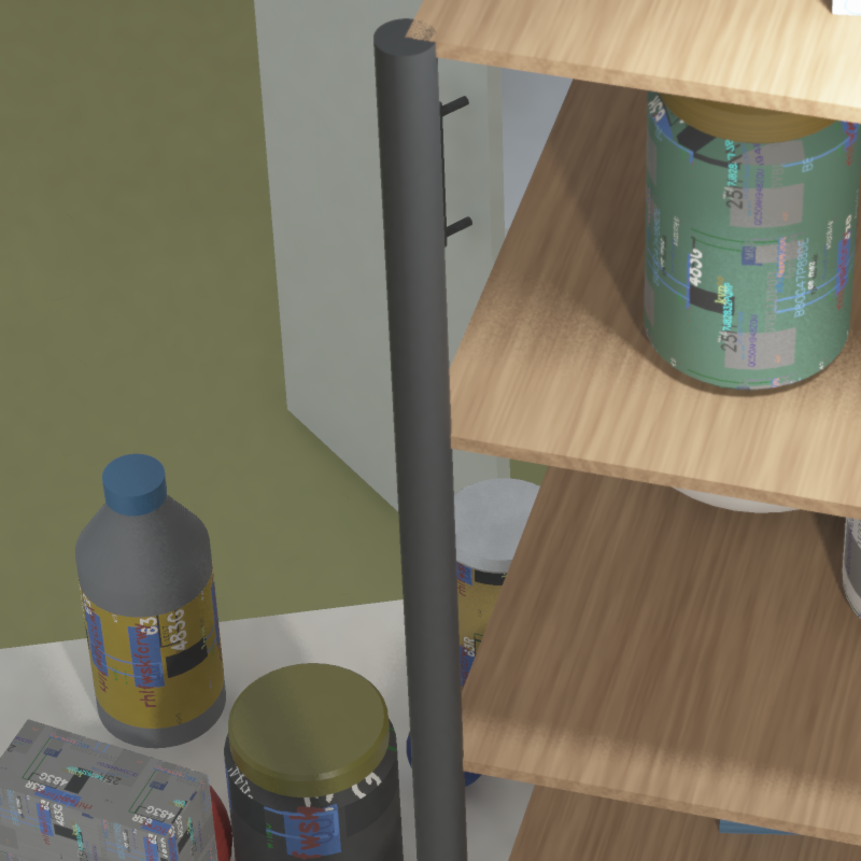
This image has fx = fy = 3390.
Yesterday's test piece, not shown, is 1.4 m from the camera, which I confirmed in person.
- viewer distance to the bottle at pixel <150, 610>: 1.65 m
